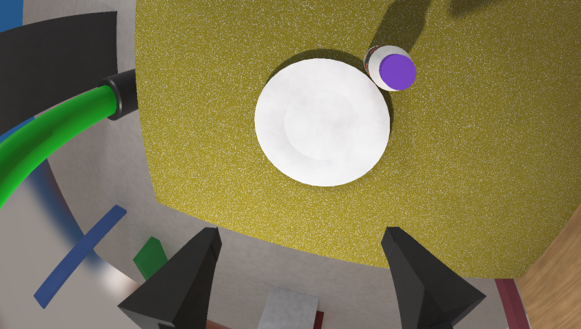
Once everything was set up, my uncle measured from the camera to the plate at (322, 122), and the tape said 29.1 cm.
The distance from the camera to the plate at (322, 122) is 29.1 cm.
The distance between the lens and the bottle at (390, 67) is 16 cm.
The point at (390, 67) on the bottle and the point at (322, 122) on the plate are 13.8 cm apart.
